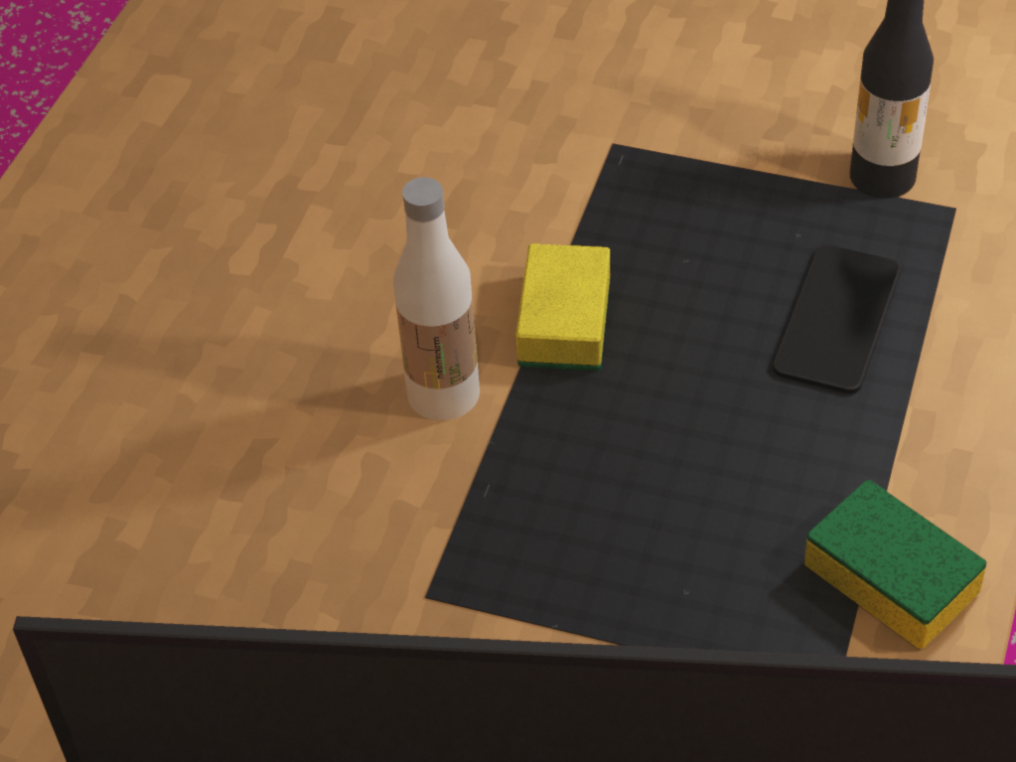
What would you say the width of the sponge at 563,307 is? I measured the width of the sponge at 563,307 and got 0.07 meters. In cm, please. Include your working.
Physical span = 7.0 cm (as stated)
There's nothing to calculate: the width is 7.0 cm.
